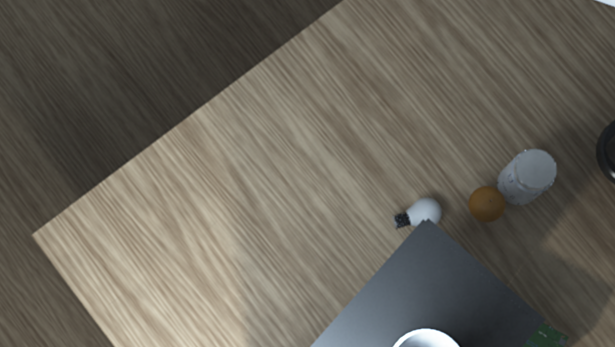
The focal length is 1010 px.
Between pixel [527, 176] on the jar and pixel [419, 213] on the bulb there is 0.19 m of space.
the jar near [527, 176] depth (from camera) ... 1.614 m
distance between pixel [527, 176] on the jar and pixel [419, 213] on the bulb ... 0.19 m
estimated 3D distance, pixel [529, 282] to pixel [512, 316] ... 0.552 m
